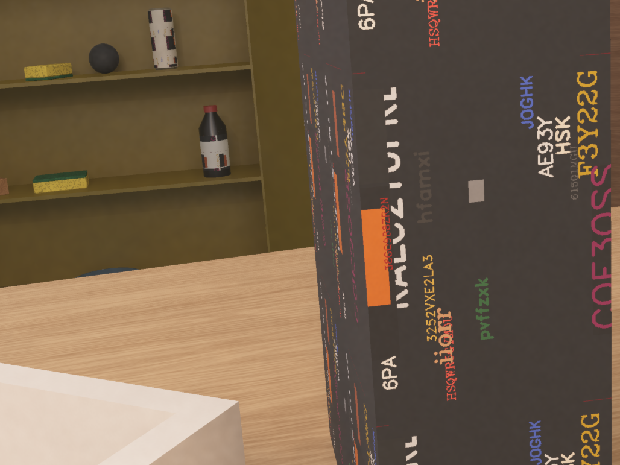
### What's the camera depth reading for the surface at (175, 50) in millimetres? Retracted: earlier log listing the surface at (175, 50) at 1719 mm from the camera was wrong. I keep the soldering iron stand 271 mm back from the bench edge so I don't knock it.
2044 mm

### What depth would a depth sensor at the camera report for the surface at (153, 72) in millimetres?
1943 mm

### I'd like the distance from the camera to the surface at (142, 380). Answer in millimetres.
466 mm

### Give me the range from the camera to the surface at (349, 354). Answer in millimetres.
261 mm

